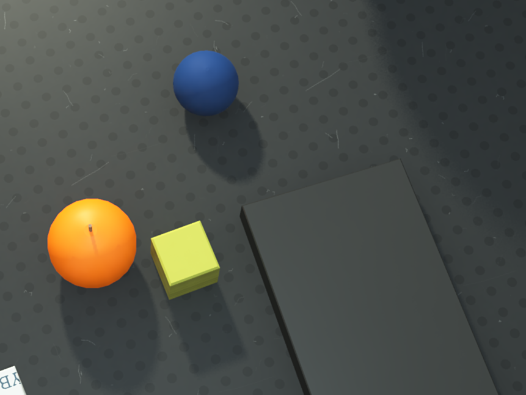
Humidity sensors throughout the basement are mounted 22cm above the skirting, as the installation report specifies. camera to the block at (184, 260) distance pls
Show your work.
True span ≈ 4.2 cm
Edges: (157, 270), (212, 249)
Span in the image = sqrt((212 - 157)^2 + (270 - 249)^2) = 59 px
Focal length ≈ 1320 px
Distance = focal length * true span / span in the image = 1320 * 4.2 / 59 = 94.0 cm
